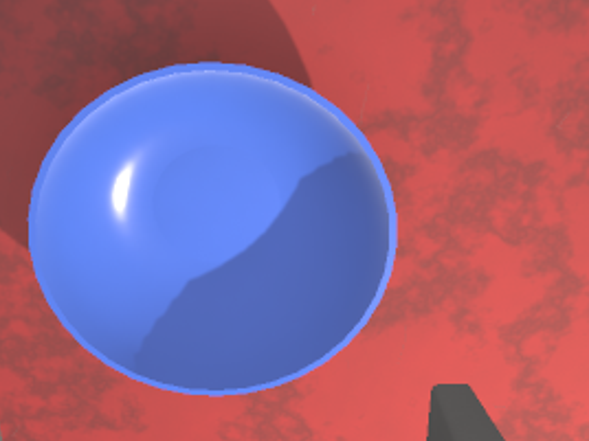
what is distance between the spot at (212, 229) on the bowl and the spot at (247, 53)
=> 8.3cm
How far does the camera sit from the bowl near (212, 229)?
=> 32.1cm
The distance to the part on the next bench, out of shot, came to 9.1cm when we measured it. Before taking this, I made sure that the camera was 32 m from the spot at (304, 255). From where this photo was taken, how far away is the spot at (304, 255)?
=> 32 m can't be right. It looks like about 32.4cm.
